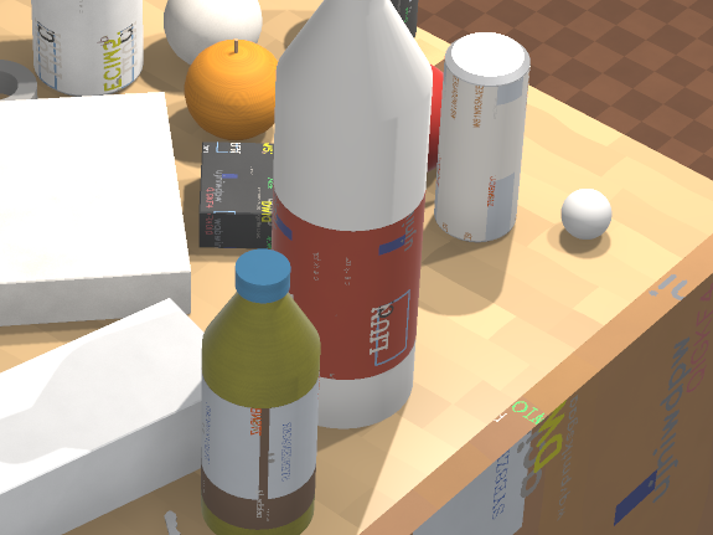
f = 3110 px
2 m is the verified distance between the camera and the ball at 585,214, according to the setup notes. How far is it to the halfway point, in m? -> 1 meter
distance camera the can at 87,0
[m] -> 2.06 meters
